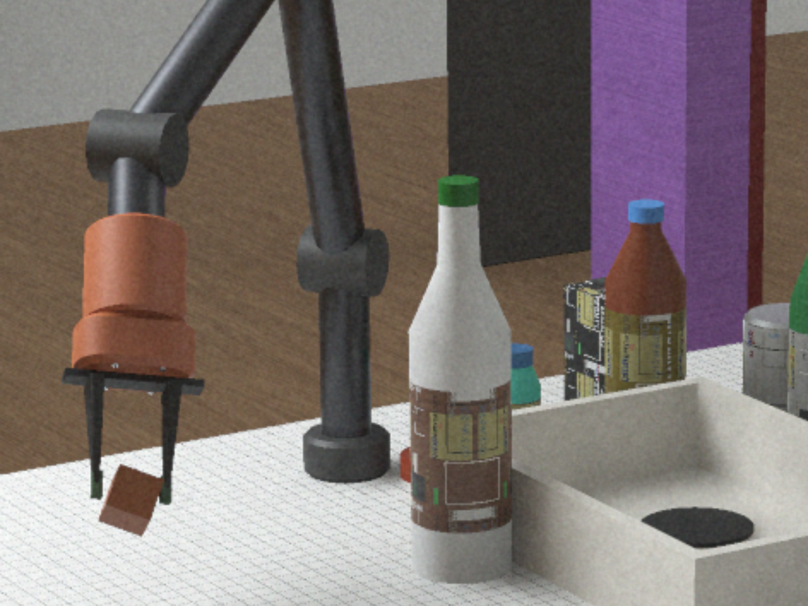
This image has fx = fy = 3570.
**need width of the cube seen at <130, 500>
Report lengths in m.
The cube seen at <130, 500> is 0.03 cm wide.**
0.03 cm can't be right. It looks like about 0.03 meters.

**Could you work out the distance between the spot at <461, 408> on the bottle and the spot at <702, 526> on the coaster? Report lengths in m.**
0.25 meters

